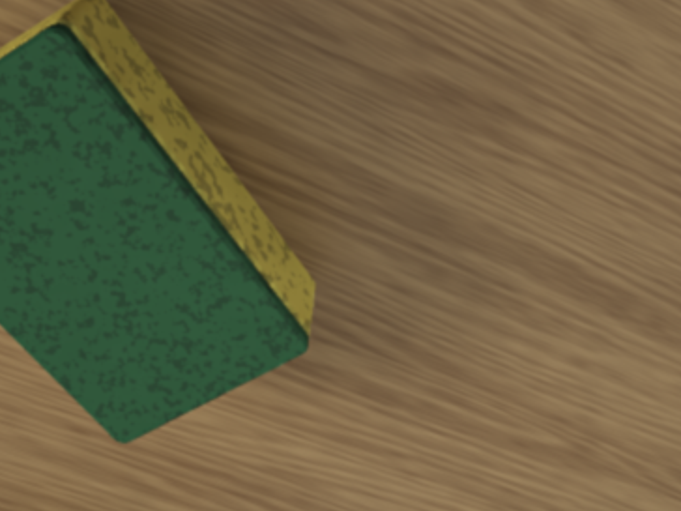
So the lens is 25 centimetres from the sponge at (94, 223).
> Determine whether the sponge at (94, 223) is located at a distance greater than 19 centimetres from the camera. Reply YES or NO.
YES
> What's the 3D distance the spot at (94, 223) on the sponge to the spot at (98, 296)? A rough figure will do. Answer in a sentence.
As the crow flies, the spot at (94, 223) on the sponge to the spot at (98, 296) is 2 centimetres.
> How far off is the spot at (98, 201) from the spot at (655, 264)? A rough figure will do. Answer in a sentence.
The straight-line distance between the spot at (655, 264) and the spot at (98, 201) is 17 centimetres.
